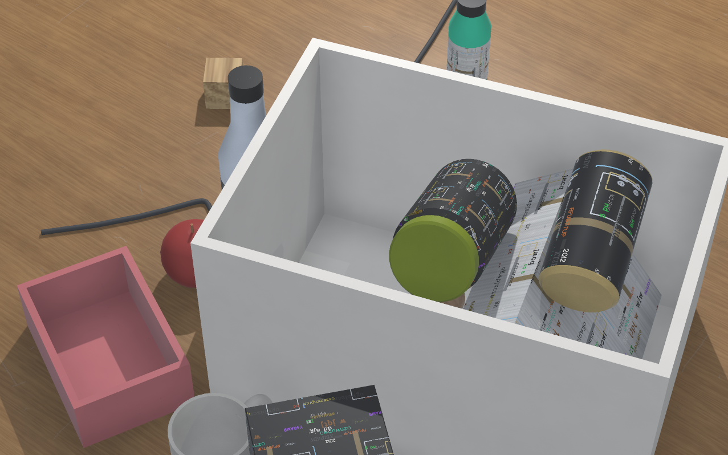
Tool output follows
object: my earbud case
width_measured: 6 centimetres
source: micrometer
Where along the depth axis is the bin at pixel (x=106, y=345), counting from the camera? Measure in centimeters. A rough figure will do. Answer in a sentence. Measured from the camera, the bin at pixel (x=106, y=345) is 139 centimetres away.
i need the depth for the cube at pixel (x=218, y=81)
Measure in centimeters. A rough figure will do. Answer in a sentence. In camera coordinates, the cube at pixel (x=218, y=81) has a depth of 158 centimetres.
